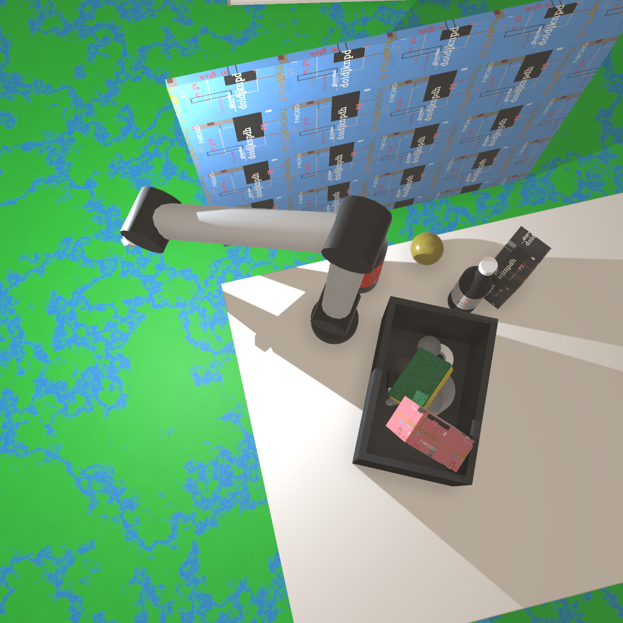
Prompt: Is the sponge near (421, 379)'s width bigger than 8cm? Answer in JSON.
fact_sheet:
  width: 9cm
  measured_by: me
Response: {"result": true}

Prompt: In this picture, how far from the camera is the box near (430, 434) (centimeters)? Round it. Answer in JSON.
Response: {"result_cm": 139}

